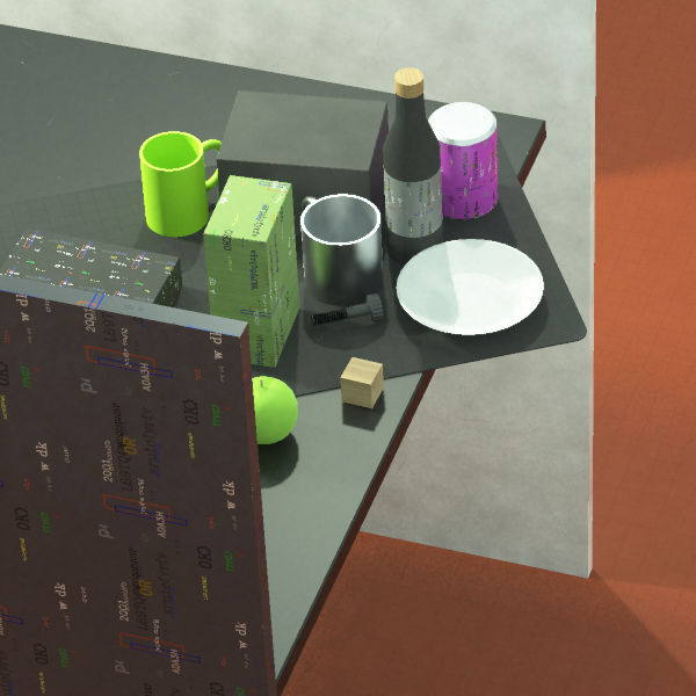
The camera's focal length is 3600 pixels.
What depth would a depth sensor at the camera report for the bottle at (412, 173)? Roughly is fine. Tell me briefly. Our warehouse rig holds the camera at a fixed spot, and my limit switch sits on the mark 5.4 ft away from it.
About 12 ft from the camera.
